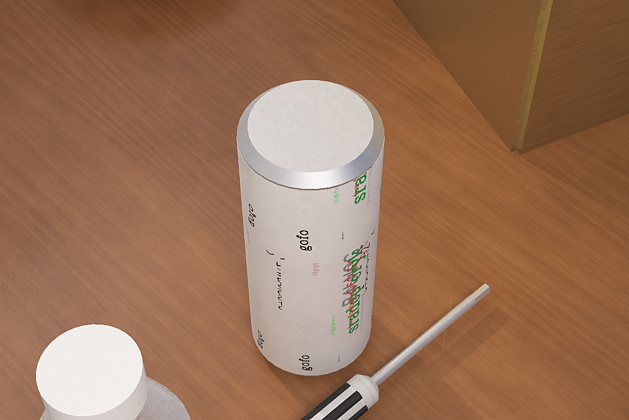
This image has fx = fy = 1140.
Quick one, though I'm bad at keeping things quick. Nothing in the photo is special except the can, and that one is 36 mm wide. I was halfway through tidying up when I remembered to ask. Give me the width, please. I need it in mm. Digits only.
36
